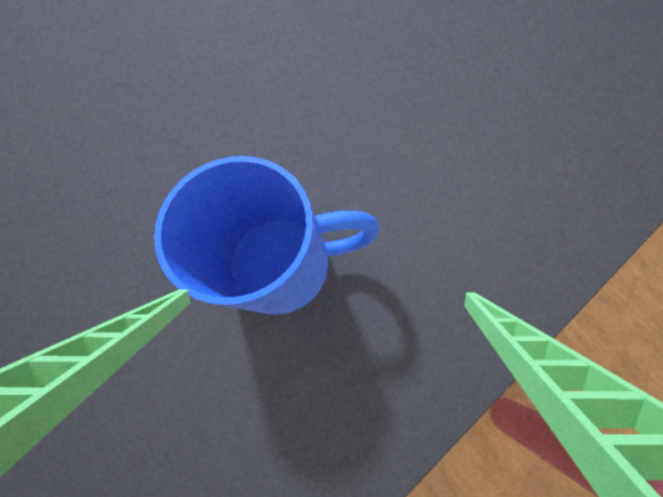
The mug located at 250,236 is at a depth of 23.8 centimeters.
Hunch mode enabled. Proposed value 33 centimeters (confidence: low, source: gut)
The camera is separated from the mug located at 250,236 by 23.8 centimeters.
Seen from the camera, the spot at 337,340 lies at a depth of 21.6 centimeters.
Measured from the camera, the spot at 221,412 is 21.1 centimeters away.
